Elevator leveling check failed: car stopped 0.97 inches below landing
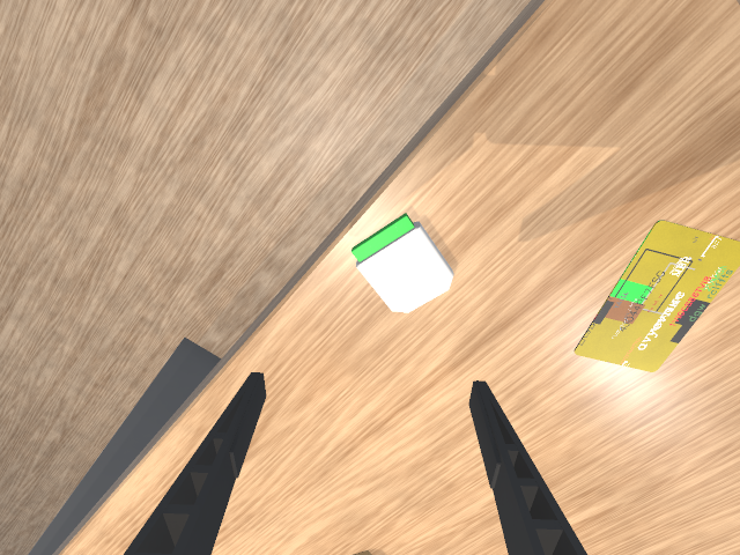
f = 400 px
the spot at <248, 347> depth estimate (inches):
9.3
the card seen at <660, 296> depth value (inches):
8.4
